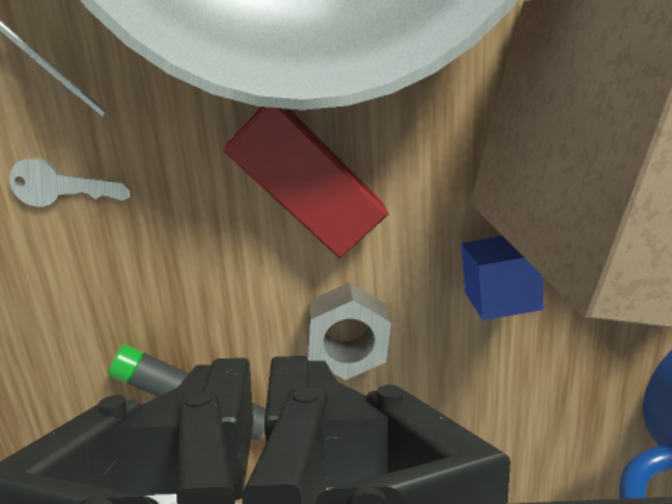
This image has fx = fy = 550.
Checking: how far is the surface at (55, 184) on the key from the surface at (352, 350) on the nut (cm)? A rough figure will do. Straight line: 14 centimeters.
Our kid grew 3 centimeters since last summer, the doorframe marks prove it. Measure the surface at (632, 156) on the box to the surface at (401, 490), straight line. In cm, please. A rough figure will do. Close to 9 centimeters.
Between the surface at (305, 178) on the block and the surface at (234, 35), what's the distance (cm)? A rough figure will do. 5 centimeters
